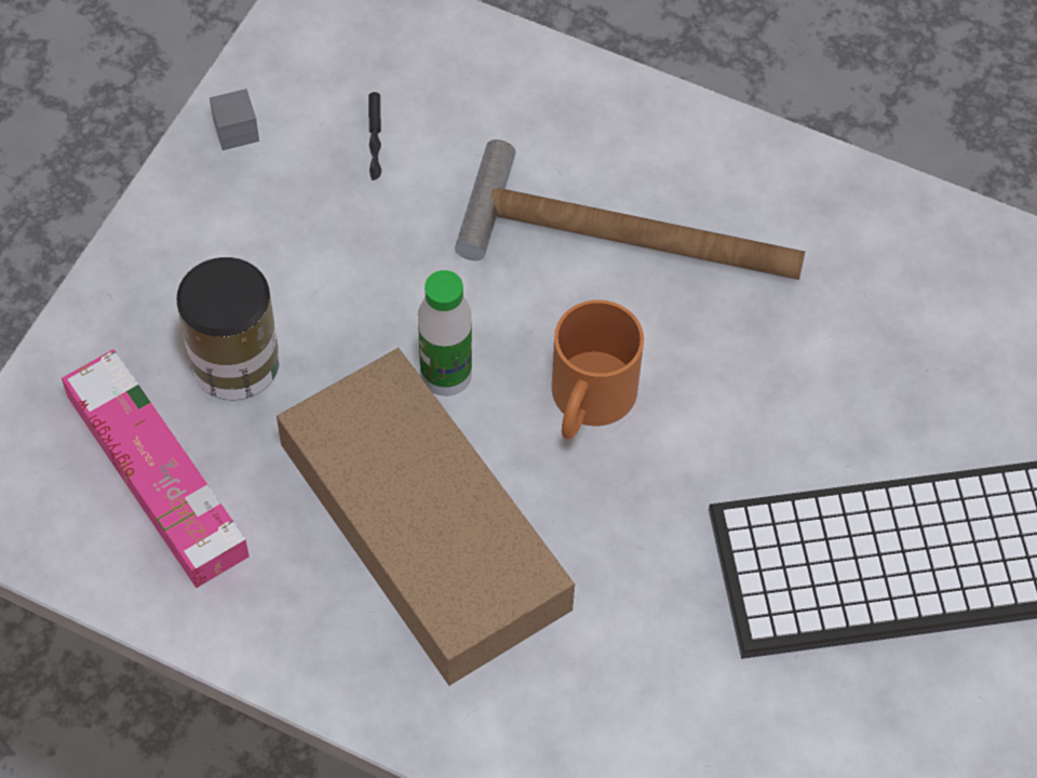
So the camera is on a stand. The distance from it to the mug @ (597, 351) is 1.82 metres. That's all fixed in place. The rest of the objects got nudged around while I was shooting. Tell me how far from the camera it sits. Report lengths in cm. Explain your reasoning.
Depth ~ 182.0 cm (from the question)
There's nothing to calculate: the depth is 182.0 cm.
